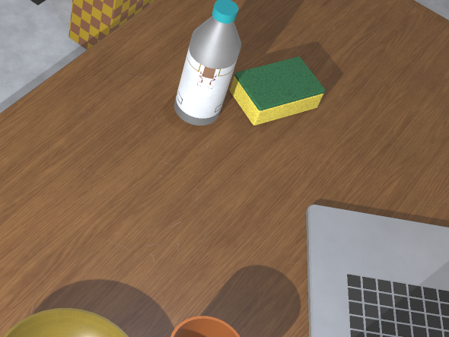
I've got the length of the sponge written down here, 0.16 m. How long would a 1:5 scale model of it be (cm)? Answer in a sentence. It works out to 3.2 centimeters.
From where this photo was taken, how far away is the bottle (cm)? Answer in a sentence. The z-distance from the camera to the bottle is 143.3 centimeters.
